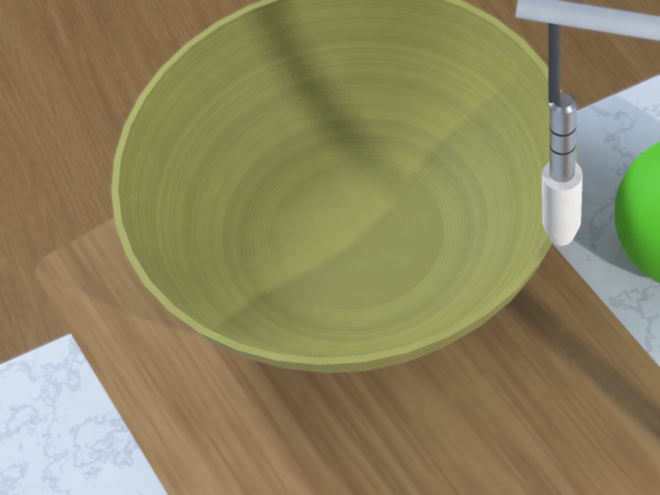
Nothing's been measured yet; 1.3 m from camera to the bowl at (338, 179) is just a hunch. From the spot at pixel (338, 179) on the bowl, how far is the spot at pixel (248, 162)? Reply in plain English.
Measured point to point, the spot at pixel (338, 179) on the bowl and the spot at pixel (248, 162) are 0.043 m apart.
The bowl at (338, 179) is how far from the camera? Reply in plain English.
In camera coordinates, the bowl at (338, 179) has a depth of 0.699 m.
